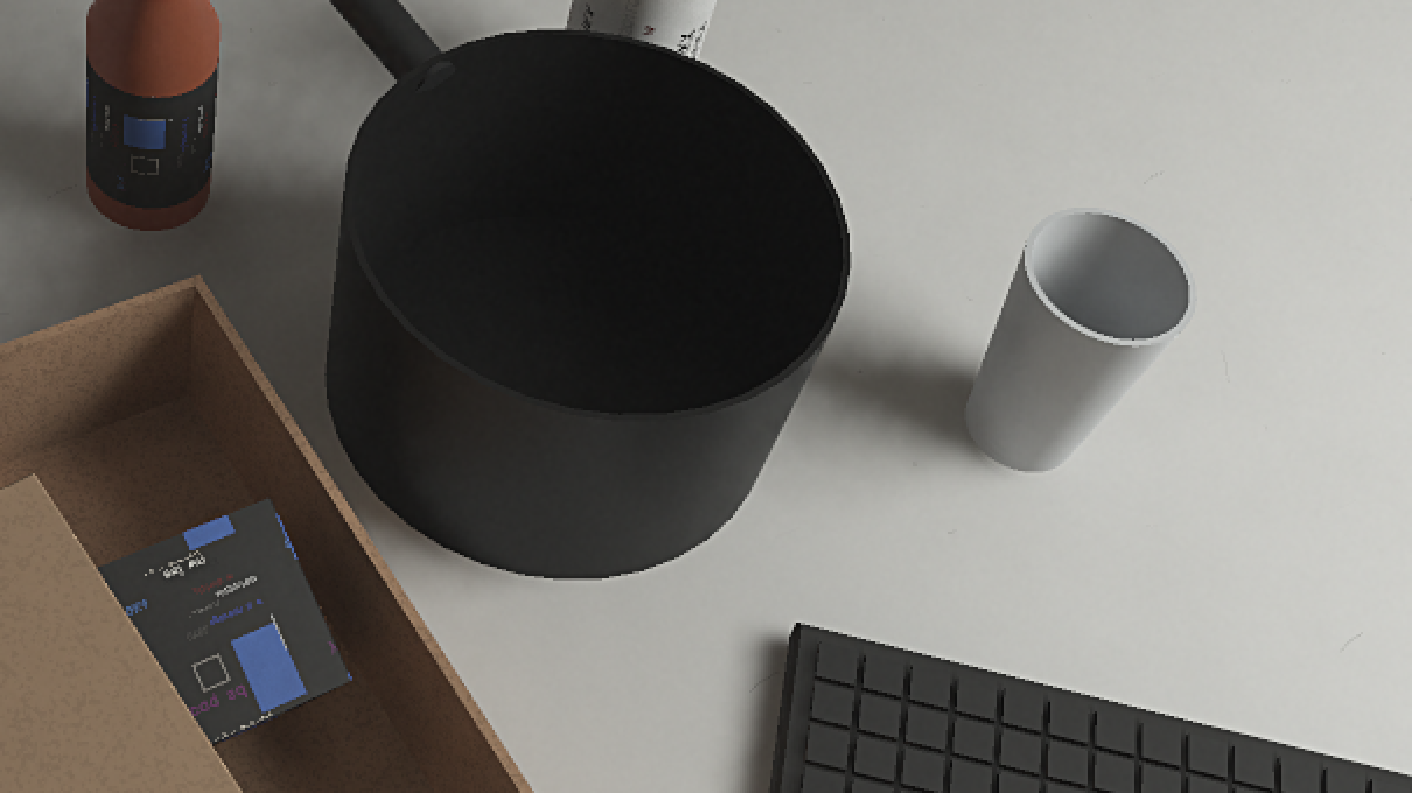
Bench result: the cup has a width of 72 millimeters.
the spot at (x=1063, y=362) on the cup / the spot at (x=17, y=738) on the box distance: 503 millimeters.
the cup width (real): 72 millimeters.
